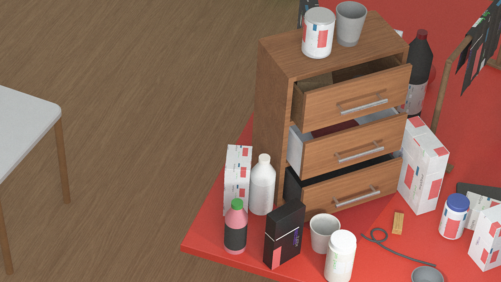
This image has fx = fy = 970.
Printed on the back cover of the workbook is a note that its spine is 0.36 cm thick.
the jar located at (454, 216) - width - 6 cm
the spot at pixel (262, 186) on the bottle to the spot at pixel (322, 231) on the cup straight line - 20 cm
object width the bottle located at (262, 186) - 6 cm
